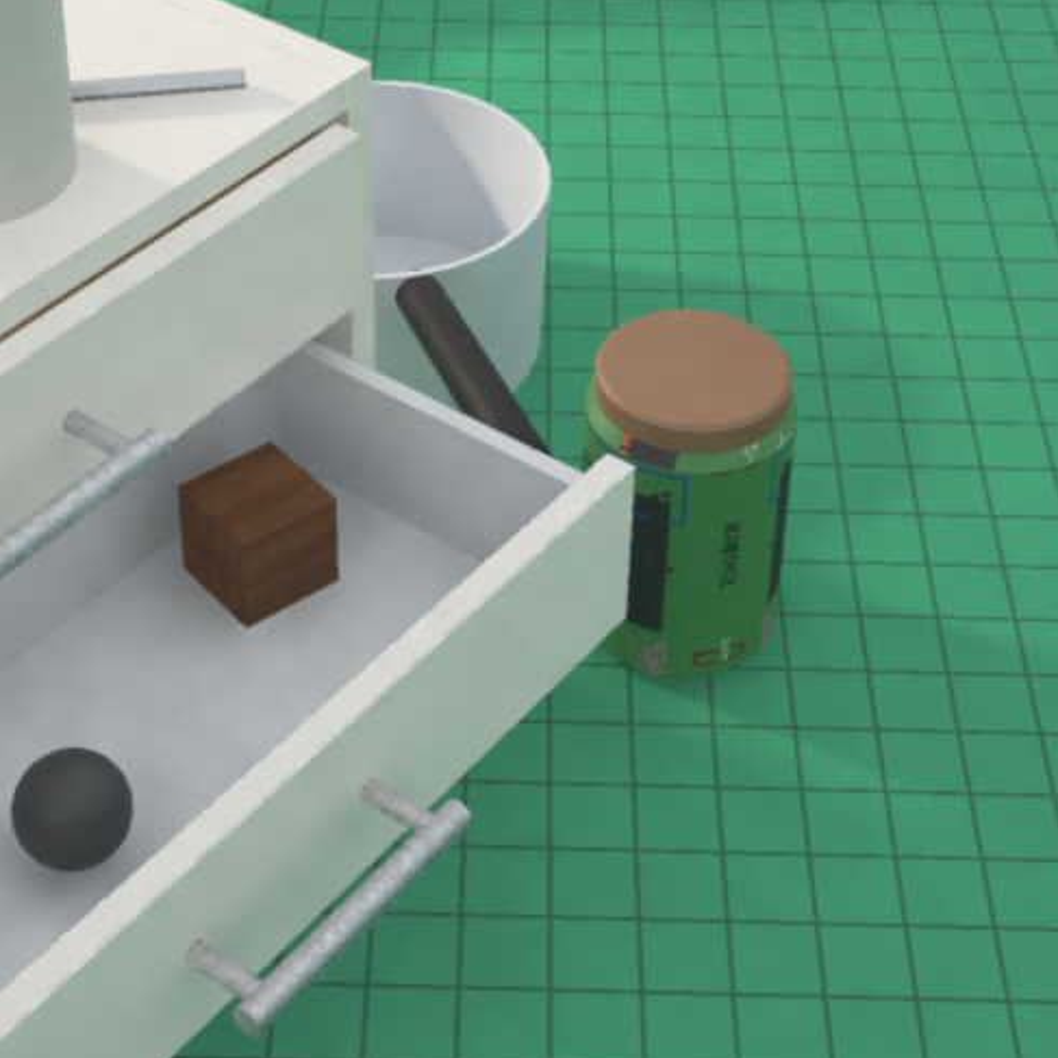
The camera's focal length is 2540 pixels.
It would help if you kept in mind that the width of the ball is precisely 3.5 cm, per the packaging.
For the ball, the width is 3.5 cm.
